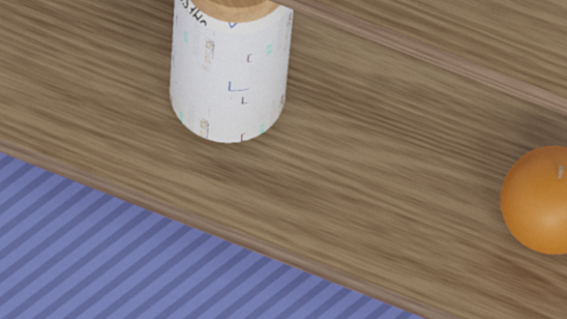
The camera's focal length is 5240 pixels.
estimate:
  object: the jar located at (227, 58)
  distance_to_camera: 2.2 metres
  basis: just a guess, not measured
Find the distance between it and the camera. Looks like 2.86 metres.
